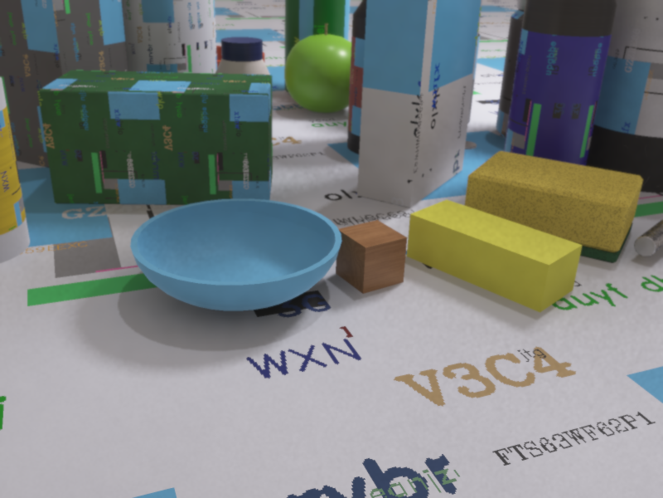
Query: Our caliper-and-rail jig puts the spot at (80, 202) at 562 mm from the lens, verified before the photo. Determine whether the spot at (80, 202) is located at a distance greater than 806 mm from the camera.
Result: no
